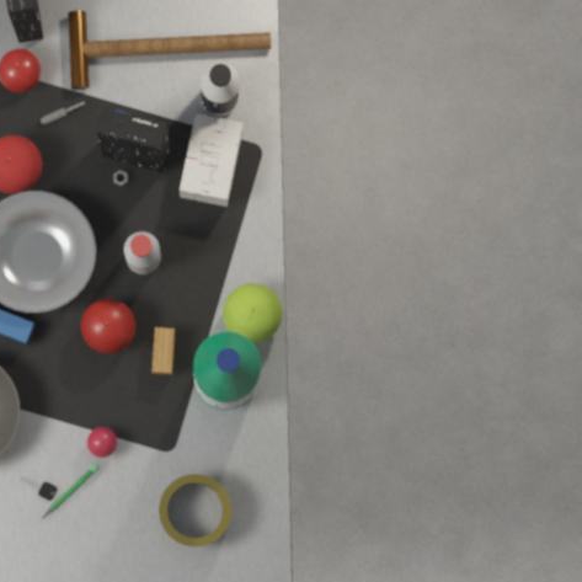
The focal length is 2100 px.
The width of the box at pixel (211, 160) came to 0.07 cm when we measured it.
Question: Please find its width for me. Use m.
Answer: About 0.07 m, going by the photo. Is 0.07 cm a typo?

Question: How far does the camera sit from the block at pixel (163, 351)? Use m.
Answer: 2.93 m

